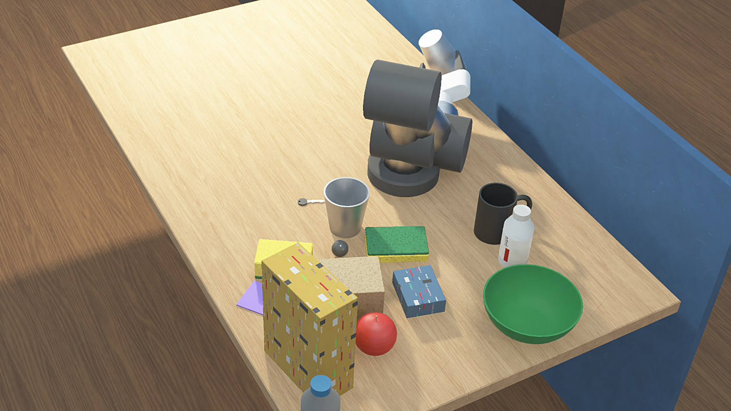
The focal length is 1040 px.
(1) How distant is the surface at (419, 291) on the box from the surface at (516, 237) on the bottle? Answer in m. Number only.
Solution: 0.2
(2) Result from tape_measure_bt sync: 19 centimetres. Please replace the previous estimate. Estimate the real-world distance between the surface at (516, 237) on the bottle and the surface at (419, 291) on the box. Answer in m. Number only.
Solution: 0.19
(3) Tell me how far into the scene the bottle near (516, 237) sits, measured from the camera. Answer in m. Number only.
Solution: 1.73
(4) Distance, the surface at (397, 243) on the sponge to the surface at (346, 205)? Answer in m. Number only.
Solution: 0.13
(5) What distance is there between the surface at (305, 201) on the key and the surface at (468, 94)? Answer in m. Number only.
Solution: 0.39
